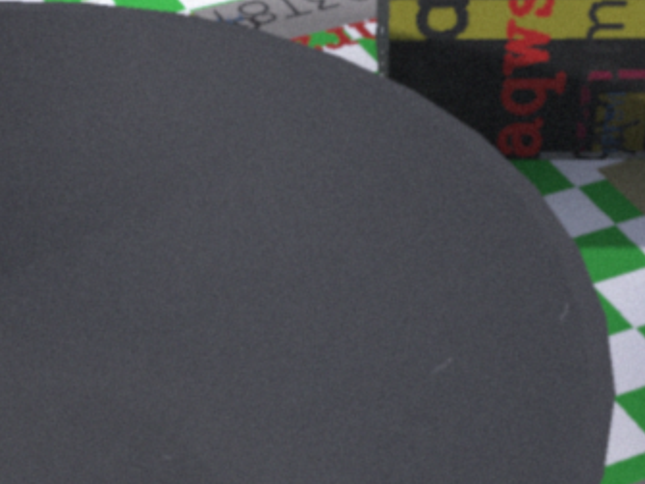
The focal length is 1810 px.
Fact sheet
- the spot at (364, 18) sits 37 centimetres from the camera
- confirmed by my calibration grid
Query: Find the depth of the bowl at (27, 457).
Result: 26 centimetres
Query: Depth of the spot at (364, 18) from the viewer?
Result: 37 centimetres
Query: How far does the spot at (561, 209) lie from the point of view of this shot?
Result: 31.7 centimetres
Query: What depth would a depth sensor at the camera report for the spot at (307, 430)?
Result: 25.9 centimetres
